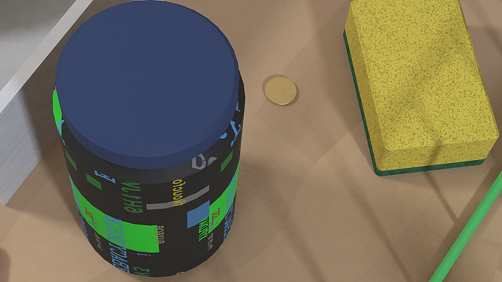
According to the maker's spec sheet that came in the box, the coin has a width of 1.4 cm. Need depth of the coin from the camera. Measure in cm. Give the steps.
Physical size = 1.4 cm, as given
Opposite edges: (264, 91), (296, 91)
Size in pixels = 296 - 264 = 32 px
Focal length ≈ 990 px
Distance = focal length × physical size / size in pixels = 990 × 1.4 / 32 = 43.3 cm
